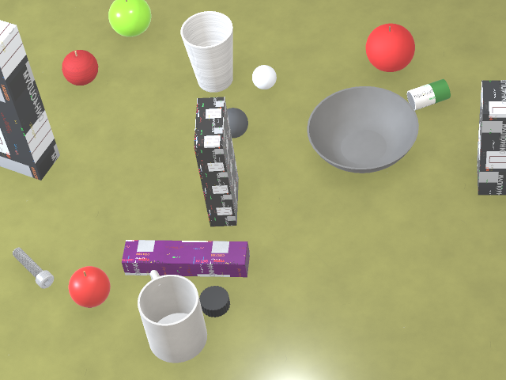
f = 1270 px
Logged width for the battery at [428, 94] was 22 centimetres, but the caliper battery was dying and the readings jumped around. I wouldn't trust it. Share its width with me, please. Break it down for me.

Distance ≈ 200.4 cm
Opposite edges: (425, 84), (432, 104)
Size in pixels = √((432 − 425)² + (104 − 84)²) = 21 px
Actual size = distance × size in pixels / focal length = 200.4 × 21 / 1270 = 3.3 cm
